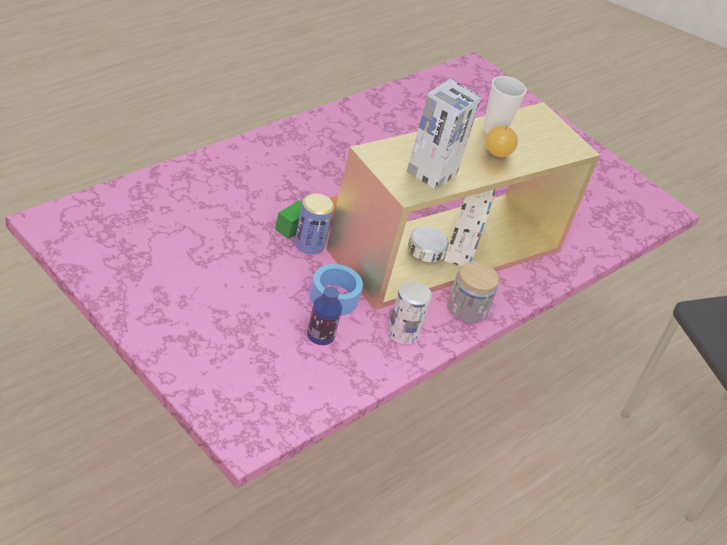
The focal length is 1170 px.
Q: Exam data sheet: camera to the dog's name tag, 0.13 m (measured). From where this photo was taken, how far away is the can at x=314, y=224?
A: 2.42 m.
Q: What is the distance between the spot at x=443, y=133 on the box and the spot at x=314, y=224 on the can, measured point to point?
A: 0.38 m.
